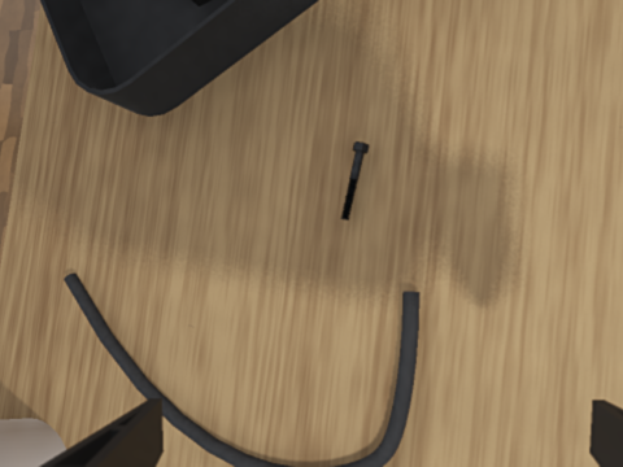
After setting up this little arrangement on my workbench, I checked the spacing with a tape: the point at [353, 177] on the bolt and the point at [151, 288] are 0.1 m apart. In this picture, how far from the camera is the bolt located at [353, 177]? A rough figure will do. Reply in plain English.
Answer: Depth: 0.21 m.
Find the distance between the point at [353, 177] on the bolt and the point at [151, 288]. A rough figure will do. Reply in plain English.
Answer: It comes to 0.1 m.
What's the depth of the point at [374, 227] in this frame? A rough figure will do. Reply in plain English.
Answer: That's 0.21 m.
